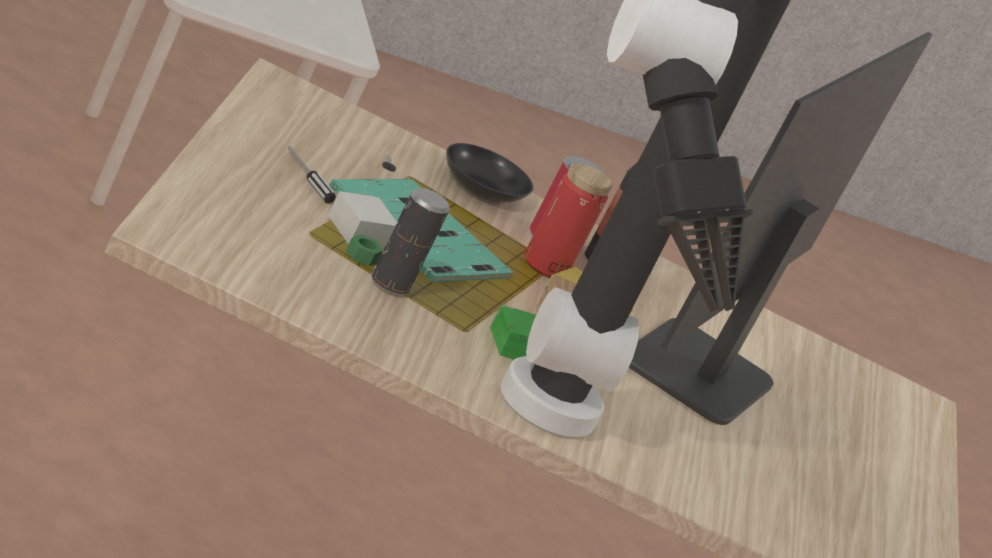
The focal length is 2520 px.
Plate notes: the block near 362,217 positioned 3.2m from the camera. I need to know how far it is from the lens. The camera is separated from the block near 362,217 by 3.2m.
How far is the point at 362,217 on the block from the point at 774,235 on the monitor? As the crow flies, the point at 362,217 on the block to the point at 774,235 on the monitor is 0.5m.
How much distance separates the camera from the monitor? The distance between the lens and the monitor is 3.2m.
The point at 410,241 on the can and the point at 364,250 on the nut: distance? Taking depth into account, the point at 410,241 on the can and the point at 364,250 on the nut are 0.1m apart.
